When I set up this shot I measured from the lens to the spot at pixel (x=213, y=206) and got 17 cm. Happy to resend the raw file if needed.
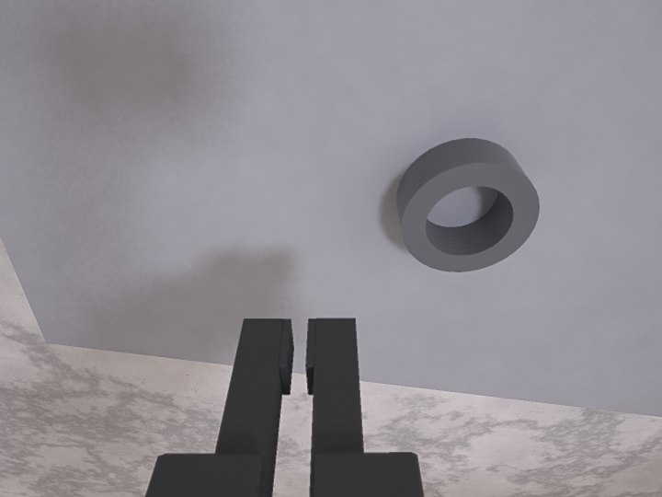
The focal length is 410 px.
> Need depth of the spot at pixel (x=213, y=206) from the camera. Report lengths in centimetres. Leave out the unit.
17
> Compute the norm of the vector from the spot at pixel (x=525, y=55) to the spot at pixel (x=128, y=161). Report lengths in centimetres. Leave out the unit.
14.5
